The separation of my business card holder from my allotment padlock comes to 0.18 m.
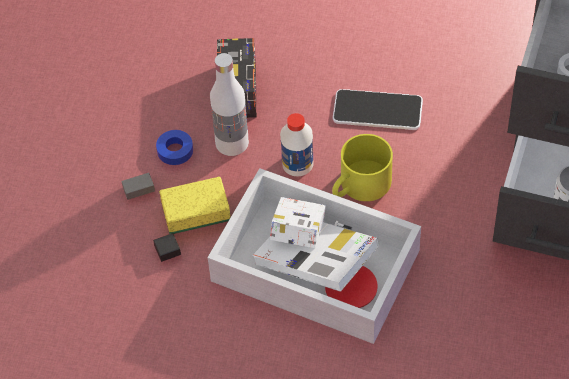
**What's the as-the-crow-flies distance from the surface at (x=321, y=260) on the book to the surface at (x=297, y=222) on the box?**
0.08 m

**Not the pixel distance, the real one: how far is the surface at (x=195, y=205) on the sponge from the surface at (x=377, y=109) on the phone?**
0.4 m

